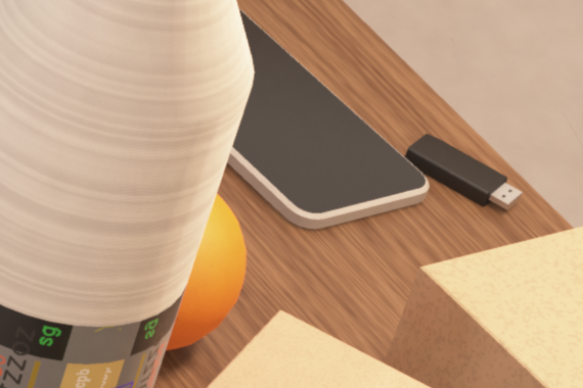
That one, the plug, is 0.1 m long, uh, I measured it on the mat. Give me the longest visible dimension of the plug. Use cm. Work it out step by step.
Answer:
True span = 10.0 cm (your figure)
Answer: 10.0 cm
